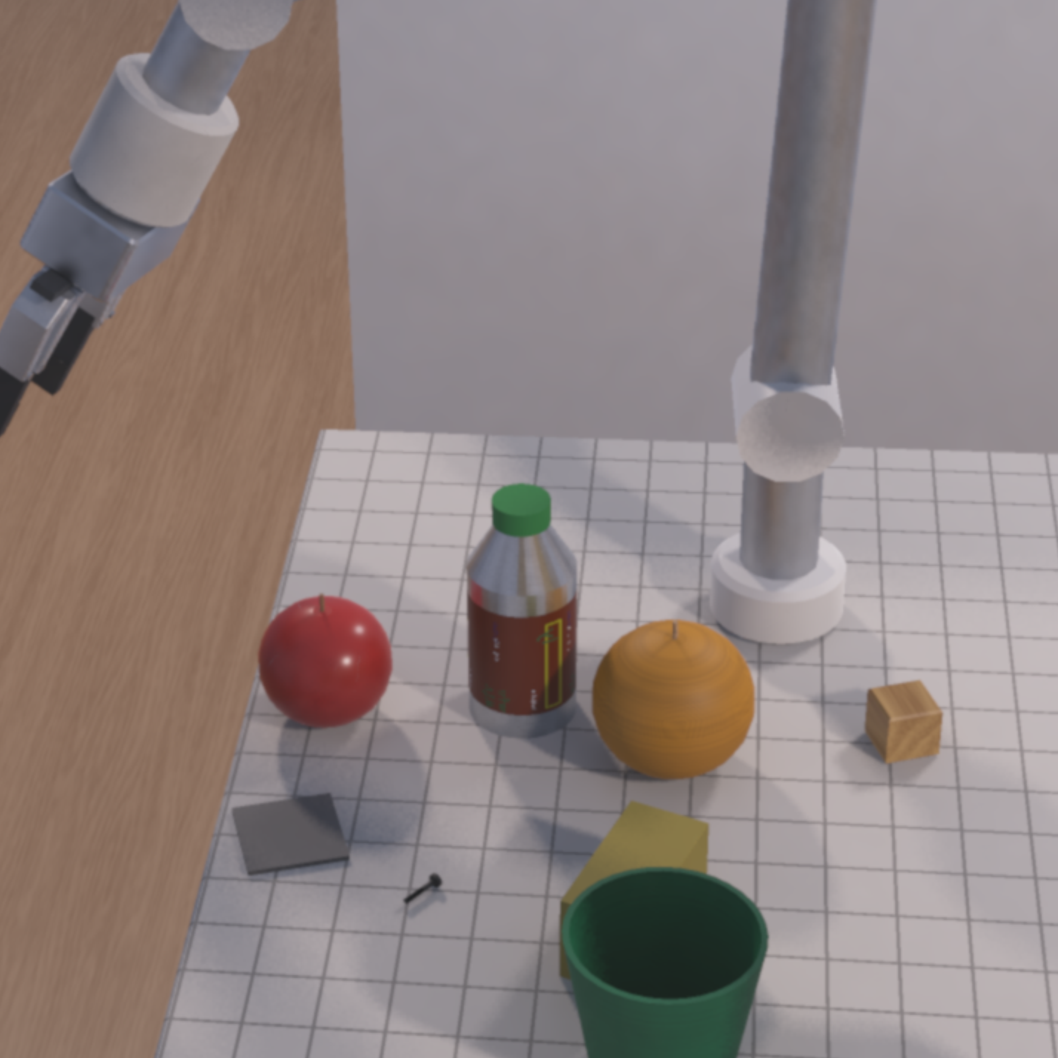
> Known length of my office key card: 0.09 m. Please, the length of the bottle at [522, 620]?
Roughly 0.14 m.
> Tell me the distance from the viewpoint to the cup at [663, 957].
Approximately 1.27 m.
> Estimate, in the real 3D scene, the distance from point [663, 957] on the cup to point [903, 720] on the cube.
Close to 0.23 m.
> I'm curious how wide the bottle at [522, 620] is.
0.05 m
